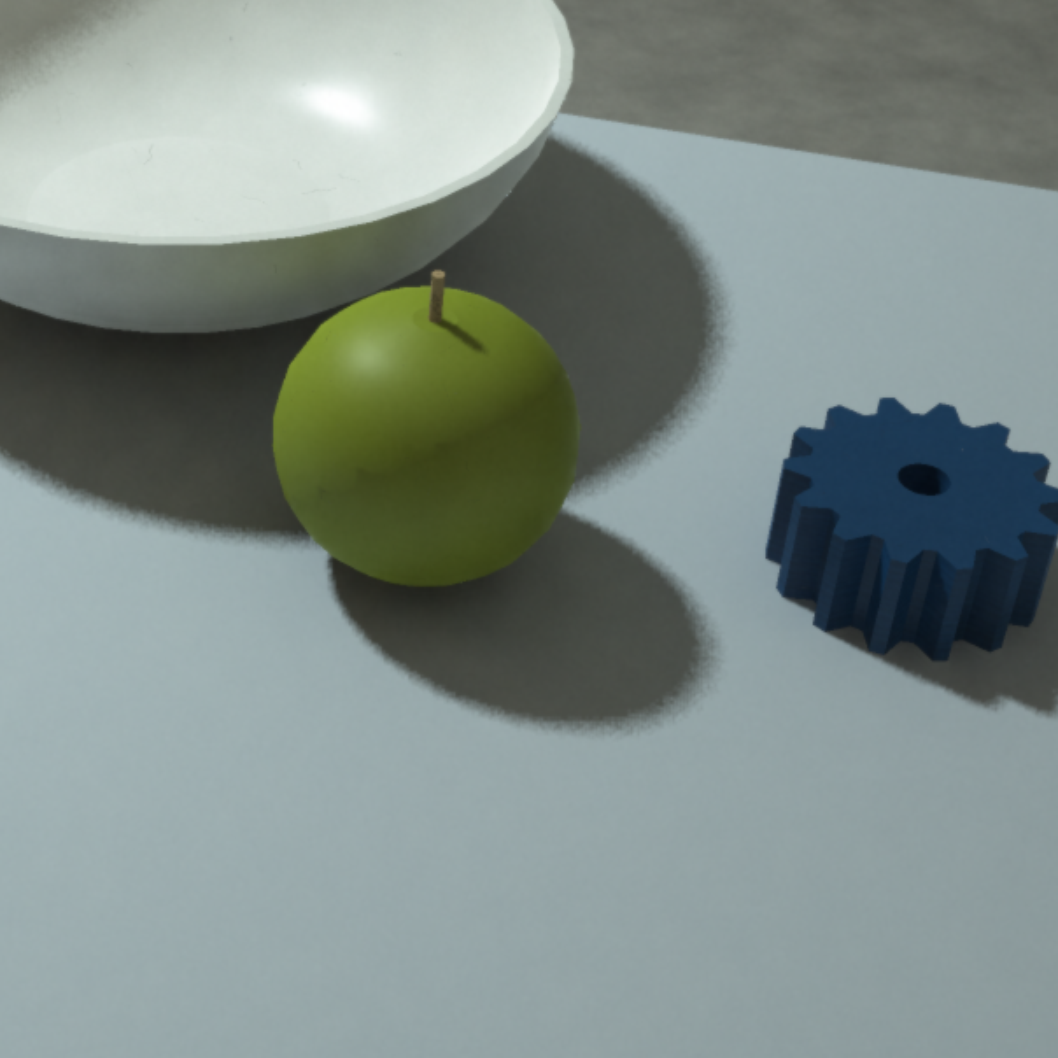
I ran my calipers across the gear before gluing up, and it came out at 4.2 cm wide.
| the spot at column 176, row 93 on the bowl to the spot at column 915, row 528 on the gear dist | 19.5 cm |
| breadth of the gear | 4.2 cm |
